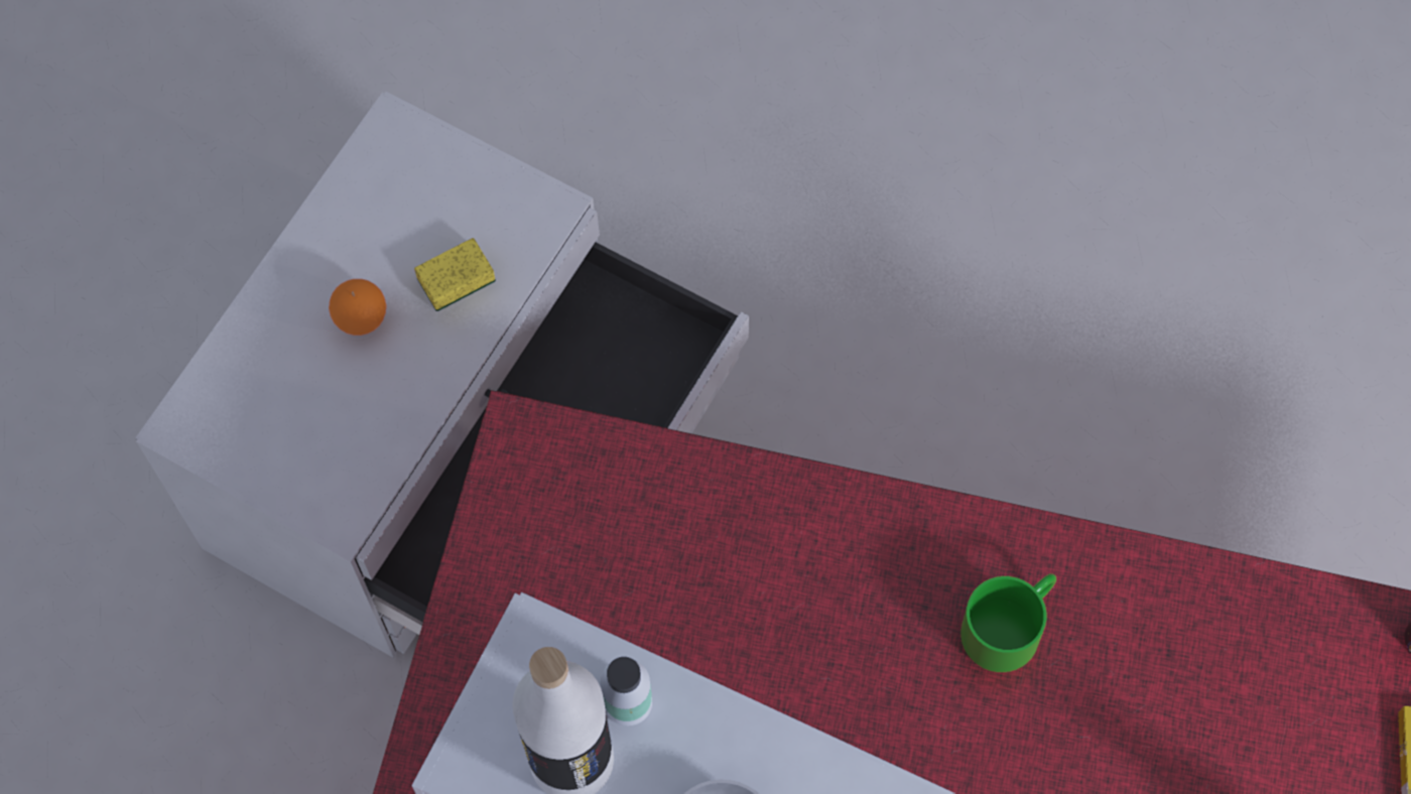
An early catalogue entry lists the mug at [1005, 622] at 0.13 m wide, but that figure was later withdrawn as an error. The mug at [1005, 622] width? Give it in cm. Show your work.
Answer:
Depth ≈ 276.8 cm
Edge pixels: (966, 609), (1044, 627)
Size in pixels = √((1044 − 966)² + (627 − 609)²) = 80 px
Focal length ≈ 2470 px
Real size = depth × size in pixels / focal length = 276.8 × 80 / 2470 = 9.0 cm
